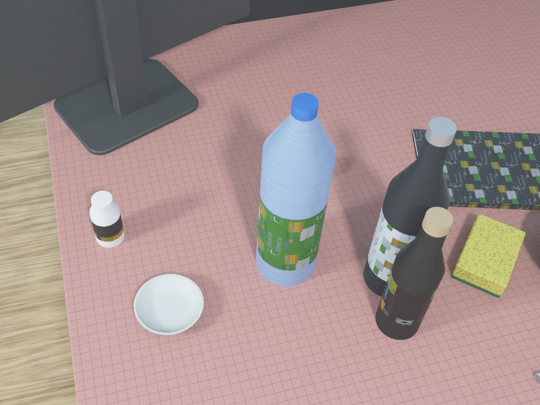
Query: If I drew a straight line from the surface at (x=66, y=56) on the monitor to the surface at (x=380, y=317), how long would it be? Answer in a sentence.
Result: Between the surface at (x=66, y=56) on the monitor and the surface at (x=380, y=317), the distance is 612 mm.
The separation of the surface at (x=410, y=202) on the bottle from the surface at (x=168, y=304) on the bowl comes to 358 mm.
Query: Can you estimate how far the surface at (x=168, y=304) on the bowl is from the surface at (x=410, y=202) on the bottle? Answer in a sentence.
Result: The Euclidean distance from the surface at (x=410, y=202) on the bottle to the surface at (x=168, y=304) on the bowl measures 358 mm.
